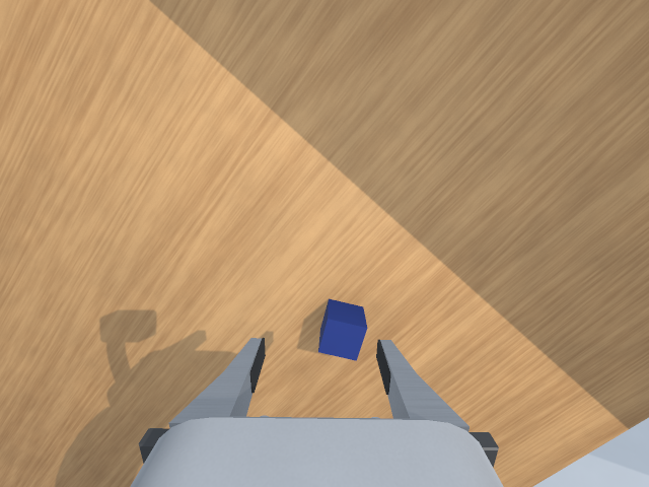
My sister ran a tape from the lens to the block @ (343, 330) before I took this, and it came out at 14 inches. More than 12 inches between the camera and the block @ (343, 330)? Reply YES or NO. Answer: YES.
